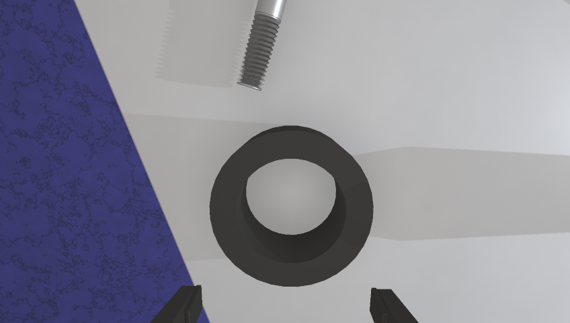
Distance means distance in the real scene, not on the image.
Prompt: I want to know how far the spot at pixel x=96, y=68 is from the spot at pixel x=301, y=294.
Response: 87.2 centimetres

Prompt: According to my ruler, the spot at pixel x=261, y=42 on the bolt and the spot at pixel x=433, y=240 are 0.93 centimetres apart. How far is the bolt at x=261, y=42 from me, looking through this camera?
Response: 21.3 centimetres

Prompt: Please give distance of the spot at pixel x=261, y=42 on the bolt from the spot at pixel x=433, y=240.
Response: About 21.6 centimetres, going by the photo. Is 0.93 centimetres a typo?

